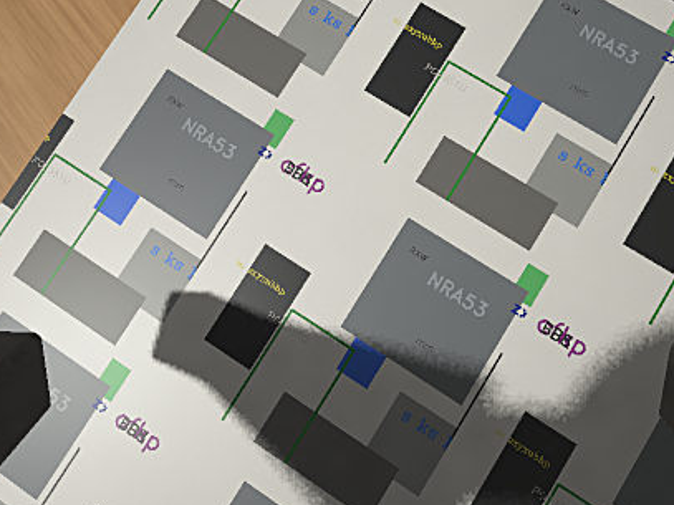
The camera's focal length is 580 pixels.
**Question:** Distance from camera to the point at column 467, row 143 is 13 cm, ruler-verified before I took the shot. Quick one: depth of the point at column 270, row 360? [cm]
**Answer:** 13.3 cm

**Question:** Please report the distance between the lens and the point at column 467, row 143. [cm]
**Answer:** 13 cm

